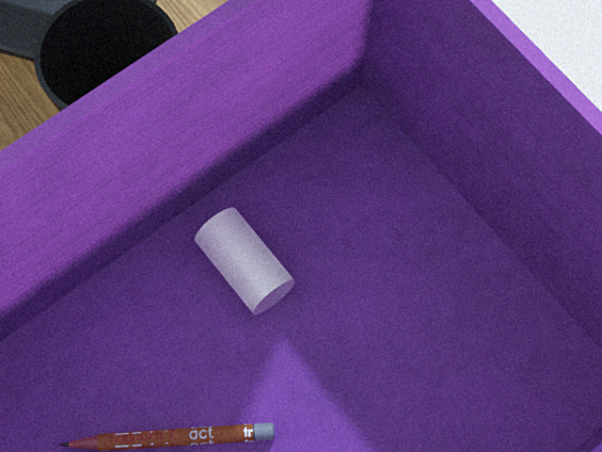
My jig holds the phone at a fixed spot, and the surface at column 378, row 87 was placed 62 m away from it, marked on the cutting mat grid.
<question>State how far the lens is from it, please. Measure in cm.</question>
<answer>I think there's been a mix-up: it looks like 61.5 cm, not 62 m.</answer>
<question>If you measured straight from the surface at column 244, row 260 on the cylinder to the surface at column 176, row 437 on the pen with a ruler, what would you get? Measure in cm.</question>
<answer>10.2 cm</answer>
